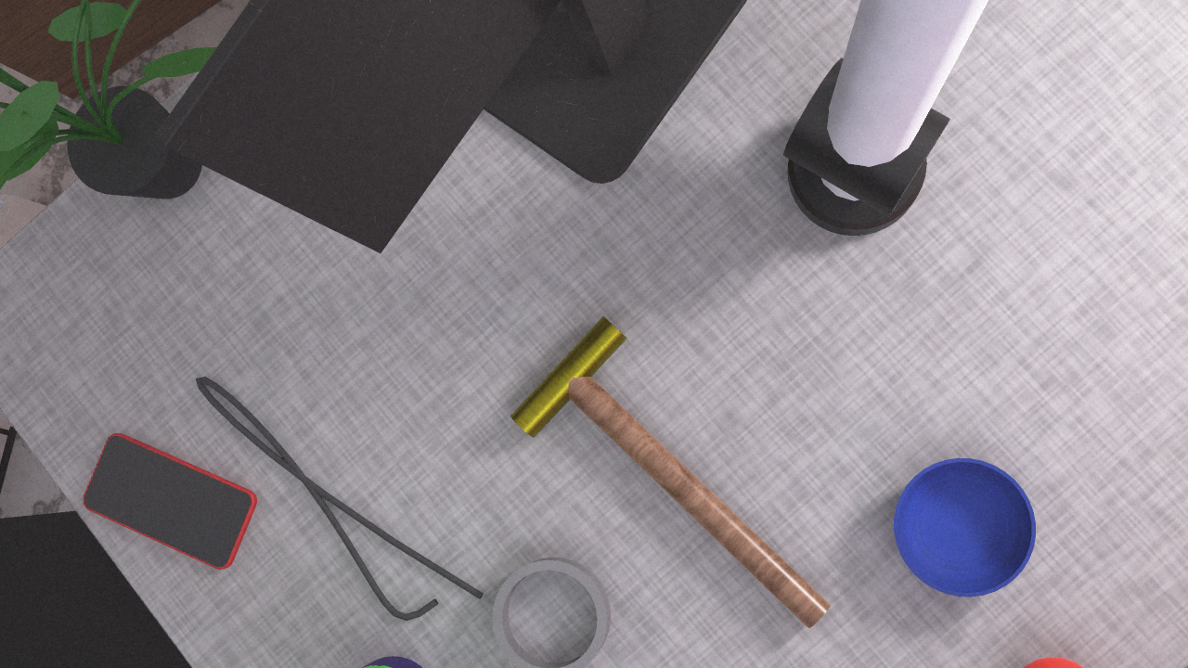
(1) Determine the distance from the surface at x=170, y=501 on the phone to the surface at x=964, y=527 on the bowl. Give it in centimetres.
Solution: 64.9 cm
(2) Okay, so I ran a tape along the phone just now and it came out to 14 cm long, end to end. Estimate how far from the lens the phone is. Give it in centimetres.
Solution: 95.4 cm
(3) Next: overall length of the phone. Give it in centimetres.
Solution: 14 cm
